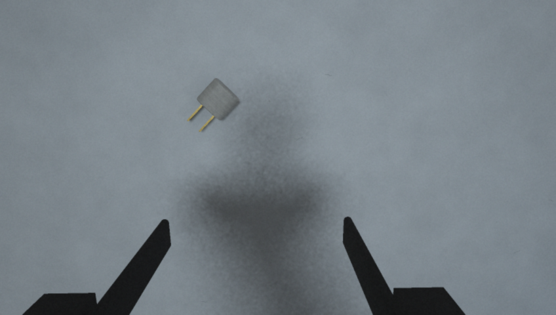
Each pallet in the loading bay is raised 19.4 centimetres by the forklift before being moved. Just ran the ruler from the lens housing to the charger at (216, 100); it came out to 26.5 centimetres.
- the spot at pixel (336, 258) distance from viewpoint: 32.4 centimetres
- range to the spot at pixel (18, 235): 30.5 centimetres
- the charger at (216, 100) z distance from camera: 26.5 centimetres
